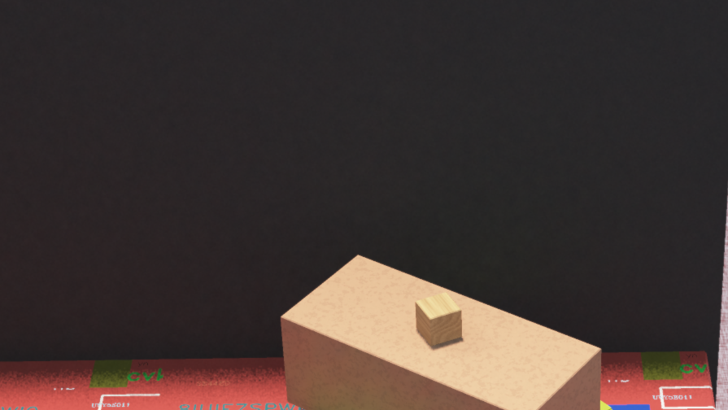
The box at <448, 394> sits 5.1 ft from the camera.
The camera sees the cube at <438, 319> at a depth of 5.2 ft.
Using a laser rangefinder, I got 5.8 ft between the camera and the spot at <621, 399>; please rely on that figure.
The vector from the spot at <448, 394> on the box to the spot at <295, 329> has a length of 0.5 ft.
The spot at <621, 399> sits 5.8 ft from the camera.
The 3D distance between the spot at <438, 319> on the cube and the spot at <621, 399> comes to 0.8 ft.
